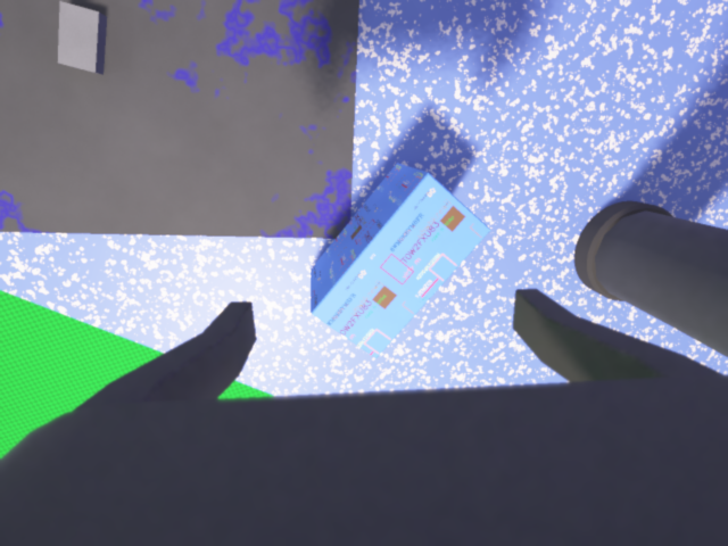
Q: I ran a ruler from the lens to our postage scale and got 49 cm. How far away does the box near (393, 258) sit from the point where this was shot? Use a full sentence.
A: The z-distance from the camera to the box near (393, 258) is 26.5 cm.
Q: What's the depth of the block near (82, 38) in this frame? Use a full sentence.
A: The distance from the camera to the block near (82, 38) is 27.6 cm.
